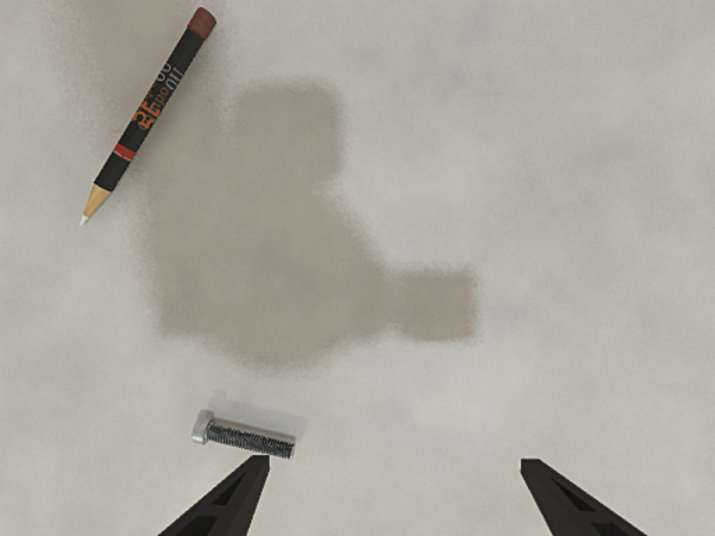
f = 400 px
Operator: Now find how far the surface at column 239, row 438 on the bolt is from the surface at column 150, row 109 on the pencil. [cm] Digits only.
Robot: 16.1
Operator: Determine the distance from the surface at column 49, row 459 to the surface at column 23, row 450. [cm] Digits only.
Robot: 1.5
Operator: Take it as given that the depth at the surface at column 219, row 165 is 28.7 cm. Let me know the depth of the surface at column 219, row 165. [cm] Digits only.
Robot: 28.7
